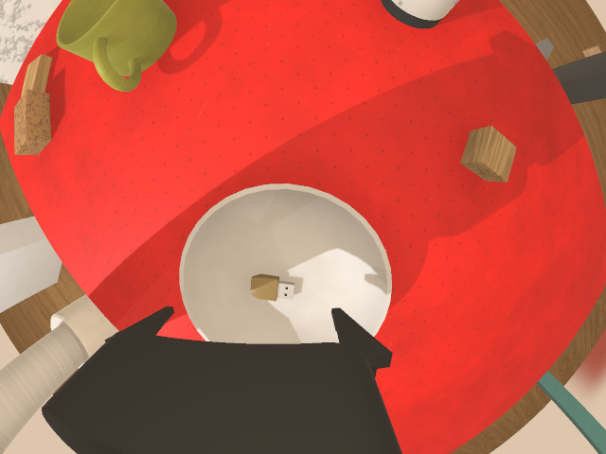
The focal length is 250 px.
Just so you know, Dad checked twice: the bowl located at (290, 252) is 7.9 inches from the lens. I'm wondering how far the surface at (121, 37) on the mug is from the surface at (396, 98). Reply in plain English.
9.3 inches
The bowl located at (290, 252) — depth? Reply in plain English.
It's 7.9 inches away.
